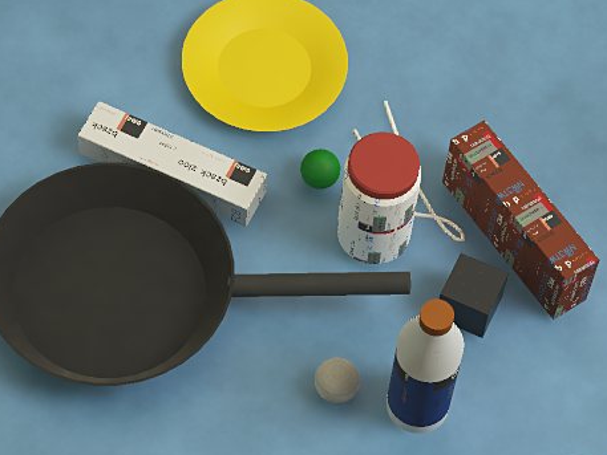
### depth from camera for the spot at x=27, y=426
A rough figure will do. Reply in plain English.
Maybe 2.1 metres.

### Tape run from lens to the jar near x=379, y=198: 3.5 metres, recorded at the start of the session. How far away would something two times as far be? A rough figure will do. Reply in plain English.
Going by the figure you gave, it's 7 metres.

